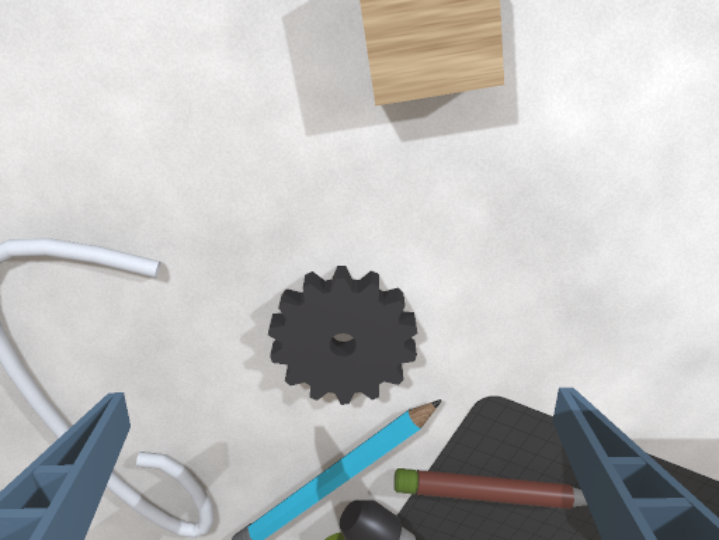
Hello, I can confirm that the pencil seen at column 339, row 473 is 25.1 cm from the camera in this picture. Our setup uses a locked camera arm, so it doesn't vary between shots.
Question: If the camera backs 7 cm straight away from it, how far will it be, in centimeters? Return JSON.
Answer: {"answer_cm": 32.1}

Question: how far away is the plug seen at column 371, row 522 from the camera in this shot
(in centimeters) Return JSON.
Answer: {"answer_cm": 25.2}

